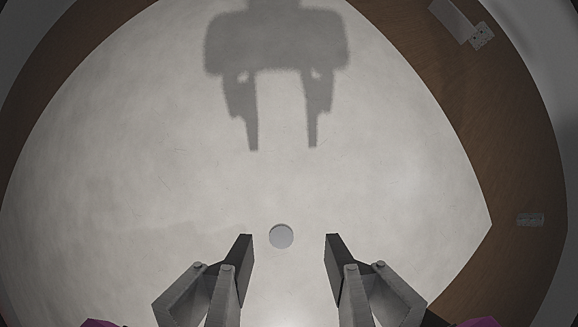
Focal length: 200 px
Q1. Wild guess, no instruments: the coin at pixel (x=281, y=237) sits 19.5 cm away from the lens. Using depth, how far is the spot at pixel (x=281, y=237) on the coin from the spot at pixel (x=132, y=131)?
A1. 22.9 cm

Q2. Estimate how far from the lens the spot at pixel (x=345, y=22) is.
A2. 24.9 cm

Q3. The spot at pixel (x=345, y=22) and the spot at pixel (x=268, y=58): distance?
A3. 14.3 cm

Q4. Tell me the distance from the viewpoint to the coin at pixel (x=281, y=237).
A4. 19.6 cm

